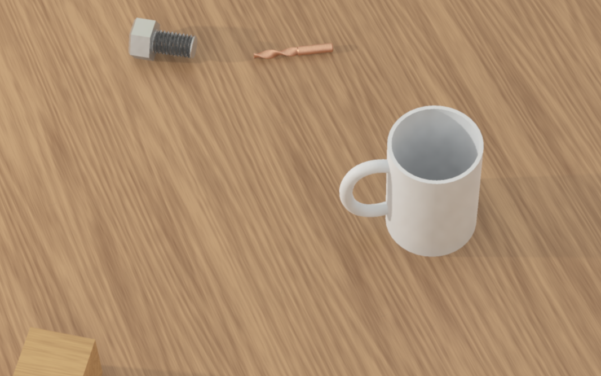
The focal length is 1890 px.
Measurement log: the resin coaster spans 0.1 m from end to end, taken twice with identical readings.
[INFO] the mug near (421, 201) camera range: 1.4 m
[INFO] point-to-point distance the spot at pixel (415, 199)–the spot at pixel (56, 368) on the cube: 0.29 m
